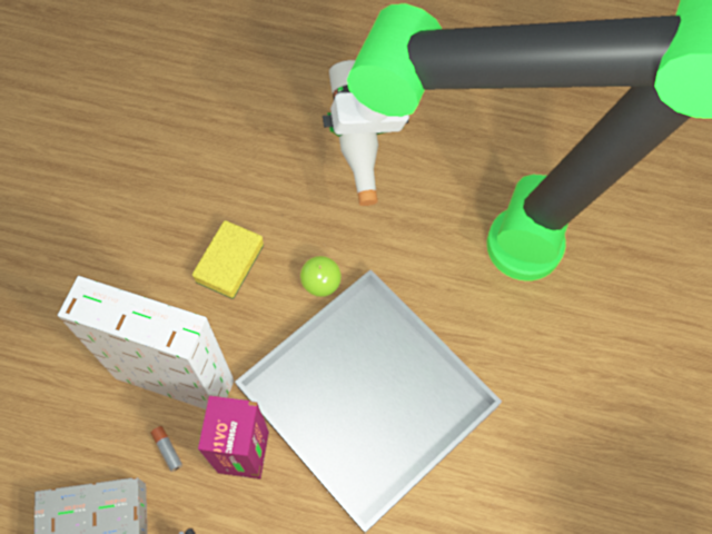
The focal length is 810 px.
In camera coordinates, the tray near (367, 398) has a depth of 50.8 inches.
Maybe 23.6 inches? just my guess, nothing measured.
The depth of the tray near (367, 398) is 50.8 inches.
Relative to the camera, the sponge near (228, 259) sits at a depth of 53.2 inches.
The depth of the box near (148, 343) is 40.3 inches.
